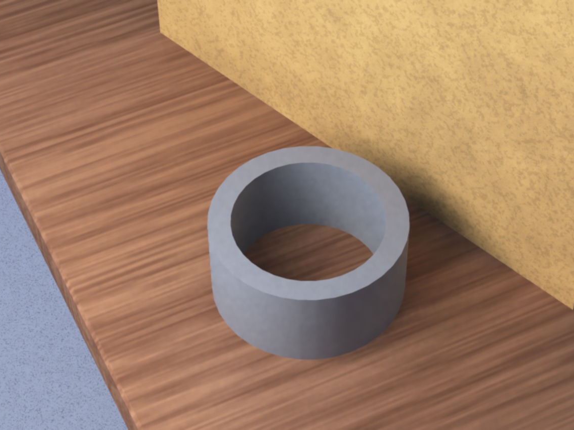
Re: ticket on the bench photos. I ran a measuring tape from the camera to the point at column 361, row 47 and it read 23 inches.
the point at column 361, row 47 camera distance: 23 inches.
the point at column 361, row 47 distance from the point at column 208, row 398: 6 inches.
